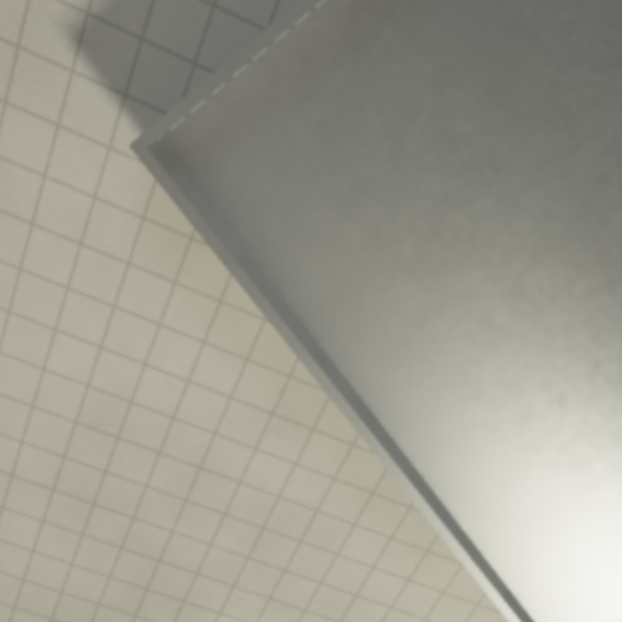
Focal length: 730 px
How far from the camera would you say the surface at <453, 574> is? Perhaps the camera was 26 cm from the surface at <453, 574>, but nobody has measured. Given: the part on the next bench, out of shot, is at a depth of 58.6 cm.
22.3 cm
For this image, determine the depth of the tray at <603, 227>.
18.5 cm
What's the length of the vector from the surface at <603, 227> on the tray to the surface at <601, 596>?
11.9 cm
